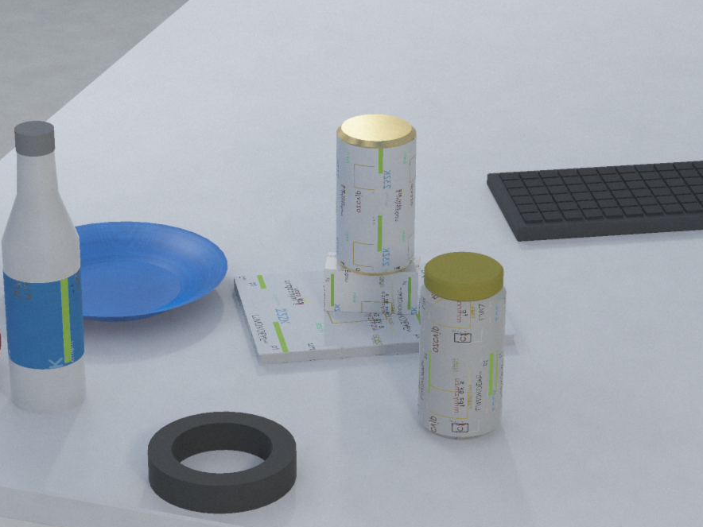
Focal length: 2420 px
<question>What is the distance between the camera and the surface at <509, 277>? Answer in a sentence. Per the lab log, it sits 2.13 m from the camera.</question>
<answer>The distance from the camera to the surface at <509, 277> is 2.13 m.</answer>
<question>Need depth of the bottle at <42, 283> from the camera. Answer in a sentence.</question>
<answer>The bottle at <42, 283> sits 1.85 m from the camera.</answer>
